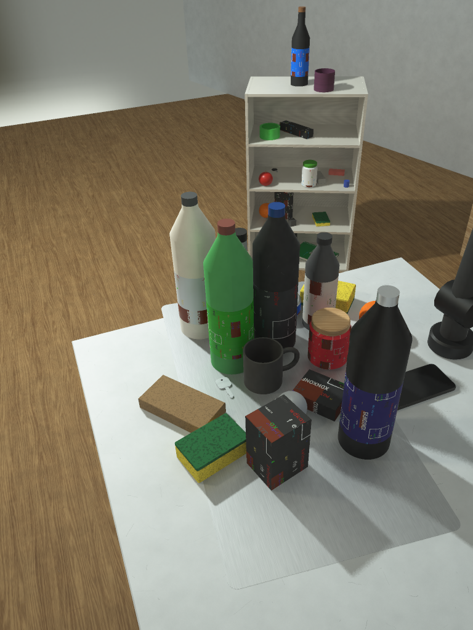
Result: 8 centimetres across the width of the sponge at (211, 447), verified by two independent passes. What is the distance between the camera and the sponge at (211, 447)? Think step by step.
True span ≈ 8.0 cm (given)
Edge pixels: (200, 427), (225, 466)
Apparent span = √((225 − 200)² + (466 − 427)²) = 46 px
Focal length ≈ 550 px
Distance from the camera = focal length × true span ÷ apparent span = 550 × 8.0 ÷ 46 = 95.7 cm
